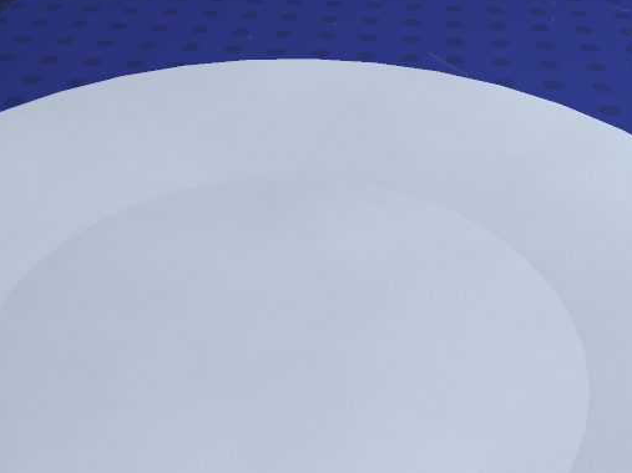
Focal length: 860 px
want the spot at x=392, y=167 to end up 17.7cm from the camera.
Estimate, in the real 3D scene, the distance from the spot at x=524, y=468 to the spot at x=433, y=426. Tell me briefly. Close to 2.2cm.
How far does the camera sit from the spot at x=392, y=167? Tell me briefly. Estimated at 28.4cm.
